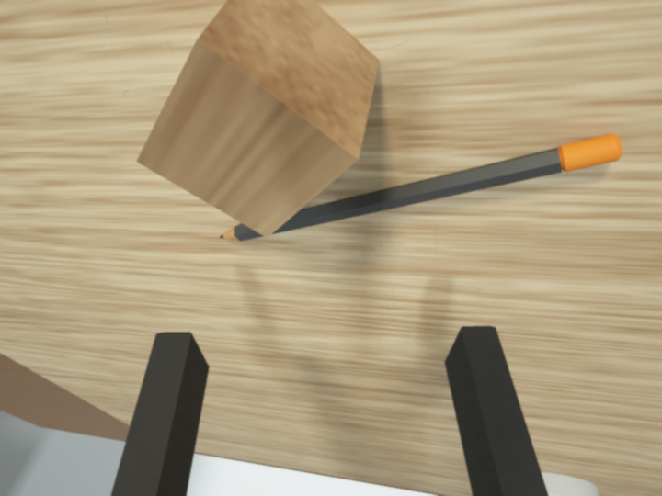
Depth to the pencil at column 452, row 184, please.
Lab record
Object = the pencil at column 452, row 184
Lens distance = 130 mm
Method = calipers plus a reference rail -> The depth is 130 mm.
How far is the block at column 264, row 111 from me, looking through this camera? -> The depth is 80 mm.
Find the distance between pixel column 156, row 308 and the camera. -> 258 mm from the camera.
